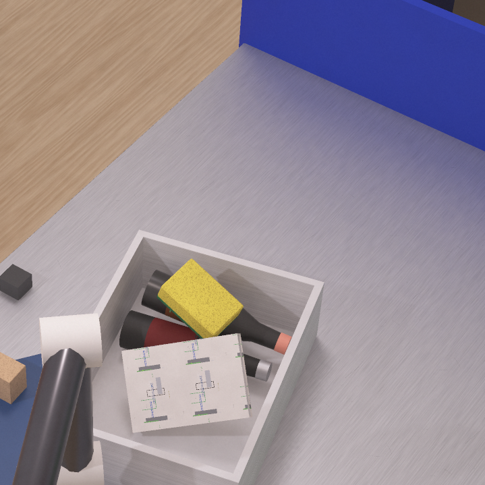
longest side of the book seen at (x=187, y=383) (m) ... 0.18
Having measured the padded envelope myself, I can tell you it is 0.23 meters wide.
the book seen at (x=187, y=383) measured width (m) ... 0.12
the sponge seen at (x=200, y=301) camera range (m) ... 2.39
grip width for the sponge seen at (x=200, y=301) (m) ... 0.11
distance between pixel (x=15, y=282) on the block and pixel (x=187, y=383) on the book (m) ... 0.37
